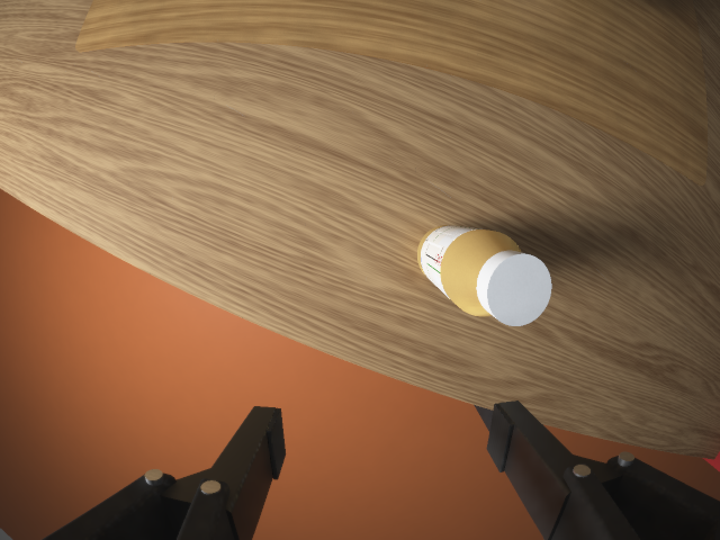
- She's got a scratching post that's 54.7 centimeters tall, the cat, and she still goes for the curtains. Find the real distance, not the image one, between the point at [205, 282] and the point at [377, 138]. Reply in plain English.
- In the real scene, the point at [205, 282] and the point at [377, 138] are separated by 17.4 centimeters, point to point.
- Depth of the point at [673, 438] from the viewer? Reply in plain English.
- The camera sees the point at [673, 438] at a depth of 29.5 centimeters.
